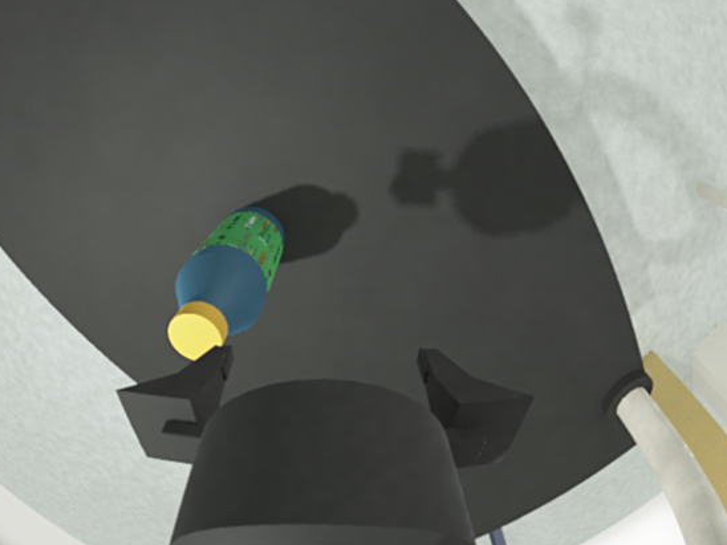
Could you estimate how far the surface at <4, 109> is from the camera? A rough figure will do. 0.23 m
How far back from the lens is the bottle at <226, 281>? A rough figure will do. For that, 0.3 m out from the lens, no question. 0.3 m
